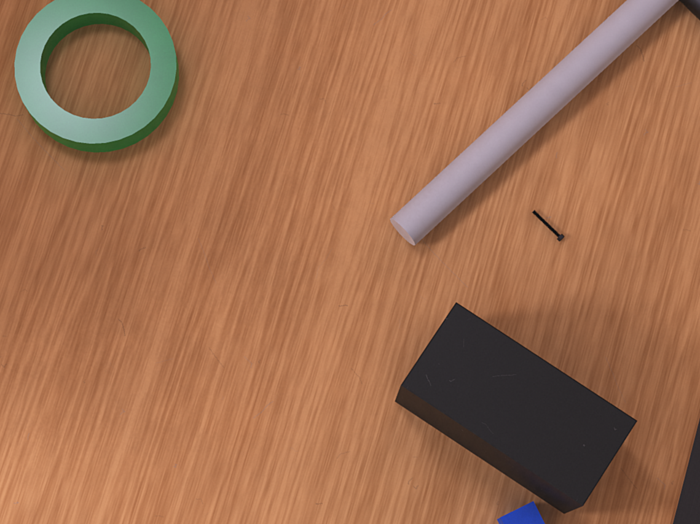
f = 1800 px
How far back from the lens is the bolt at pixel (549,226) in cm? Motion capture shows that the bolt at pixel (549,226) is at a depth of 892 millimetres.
89.2cm
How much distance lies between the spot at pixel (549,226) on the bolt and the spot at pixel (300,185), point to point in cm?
12.5cm
